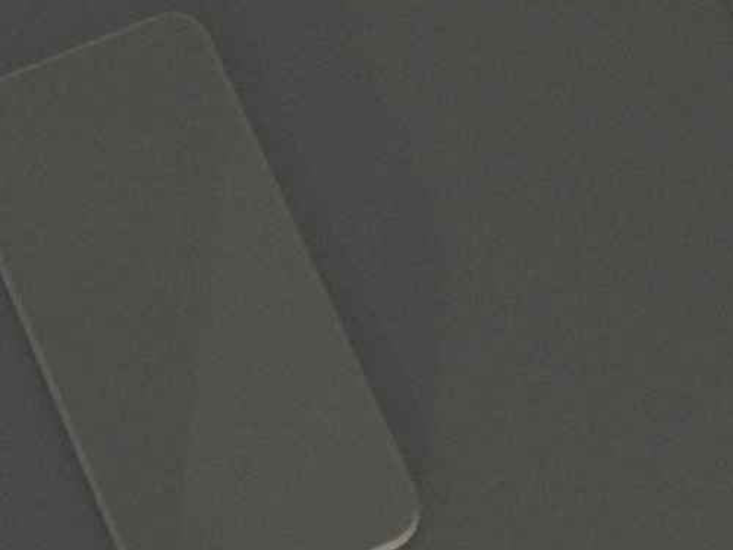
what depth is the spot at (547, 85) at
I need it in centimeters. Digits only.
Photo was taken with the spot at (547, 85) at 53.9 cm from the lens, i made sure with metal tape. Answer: 53.9
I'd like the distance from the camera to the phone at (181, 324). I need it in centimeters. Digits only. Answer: 50.8
